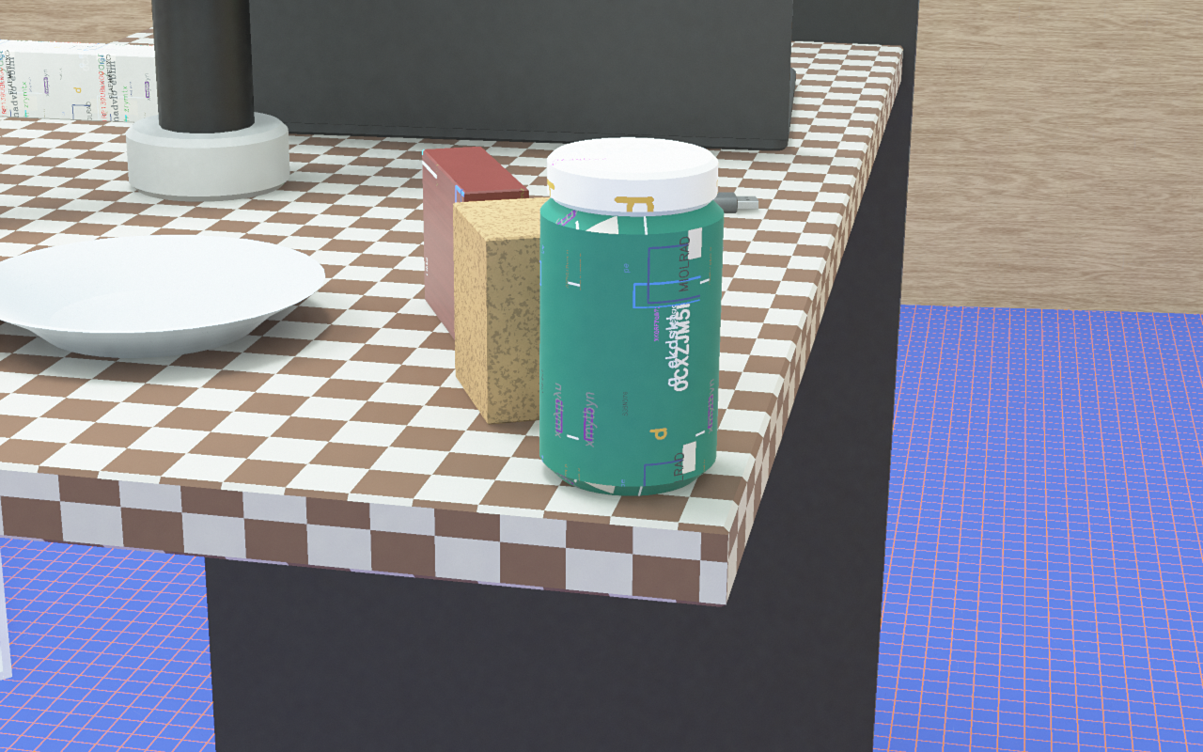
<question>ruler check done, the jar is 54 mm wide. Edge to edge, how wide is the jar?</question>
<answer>54 mm.</answer>
